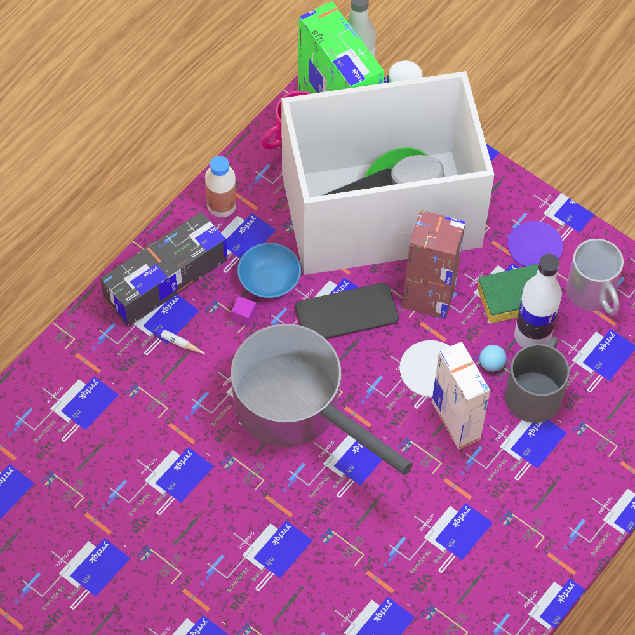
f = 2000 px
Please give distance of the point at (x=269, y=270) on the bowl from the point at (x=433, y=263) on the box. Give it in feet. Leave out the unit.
1
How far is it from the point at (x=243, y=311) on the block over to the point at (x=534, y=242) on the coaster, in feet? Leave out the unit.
1.6
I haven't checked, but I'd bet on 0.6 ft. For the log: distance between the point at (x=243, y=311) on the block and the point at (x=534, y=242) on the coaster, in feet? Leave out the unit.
1.6
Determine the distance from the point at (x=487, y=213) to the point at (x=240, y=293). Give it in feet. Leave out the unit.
1.4
